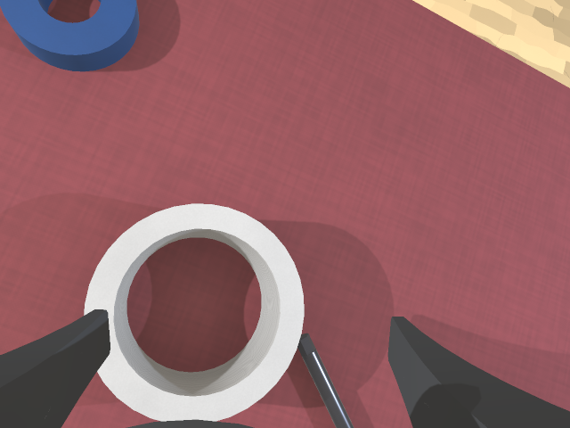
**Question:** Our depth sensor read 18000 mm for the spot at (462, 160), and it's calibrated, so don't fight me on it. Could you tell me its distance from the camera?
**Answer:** That 18000 mm doesn't fit this picture. I'd estimate 297 mm.

